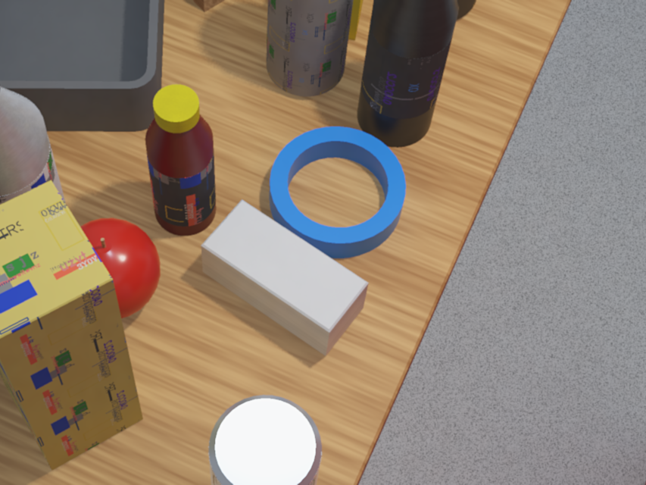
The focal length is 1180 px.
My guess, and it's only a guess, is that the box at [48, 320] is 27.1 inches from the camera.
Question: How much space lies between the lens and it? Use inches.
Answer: ~24.4 inches

